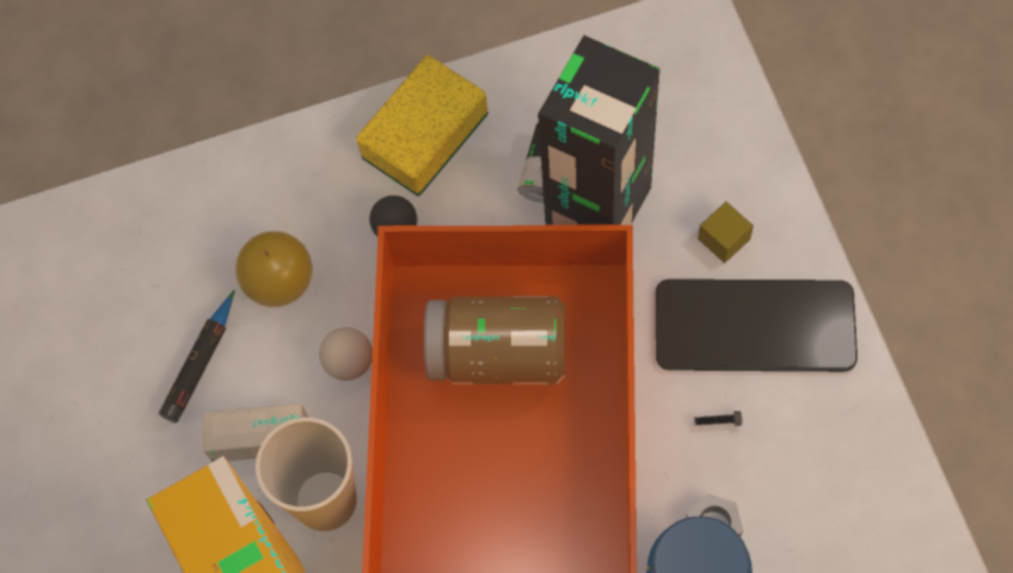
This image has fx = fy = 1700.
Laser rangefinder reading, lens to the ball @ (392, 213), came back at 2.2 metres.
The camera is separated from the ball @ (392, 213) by 2.2 metres.
